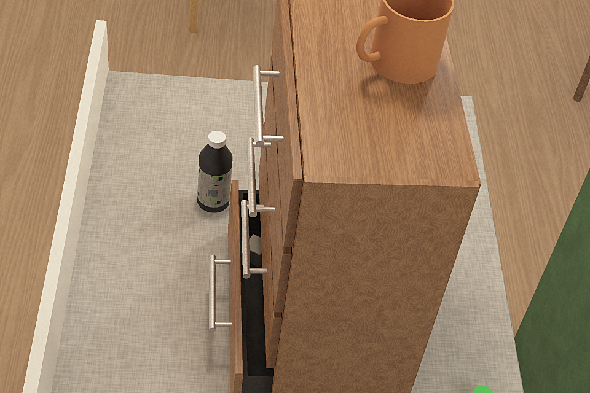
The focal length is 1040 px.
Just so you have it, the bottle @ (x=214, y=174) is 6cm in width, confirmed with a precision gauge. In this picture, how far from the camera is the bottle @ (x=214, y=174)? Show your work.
Physical size = 6.0 cm (from the question)
Opposite edges: (198, 170), (231, 173)
Size in pixels = sqrt((231 - 198)^2 + (173 - 170)^2) = 33 px
Distance from the camera = focal length * physical size / size in pixels = 1040 * 6.0 / 33 = 189.1 cm
